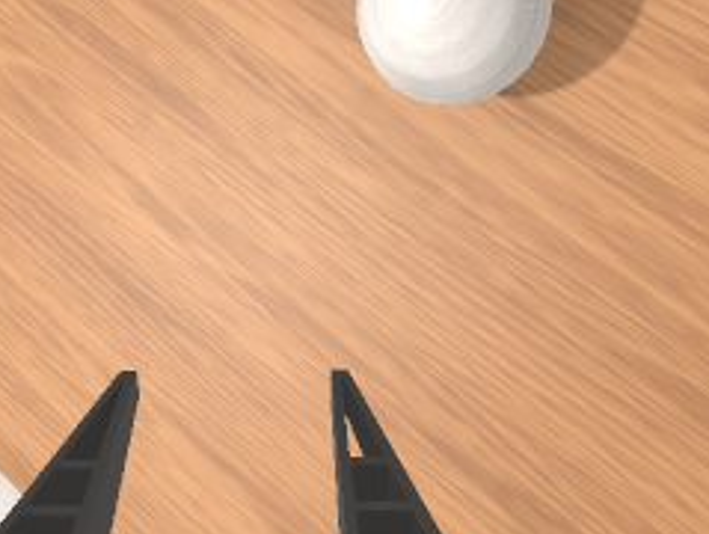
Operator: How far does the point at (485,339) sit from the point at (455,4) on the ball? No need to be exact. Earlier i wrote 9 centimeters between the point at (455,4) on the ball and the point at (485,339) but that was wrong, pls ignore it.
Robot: 12 centimeters
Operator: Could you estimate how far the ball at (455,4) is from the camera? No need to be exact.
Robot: 24 centimeters
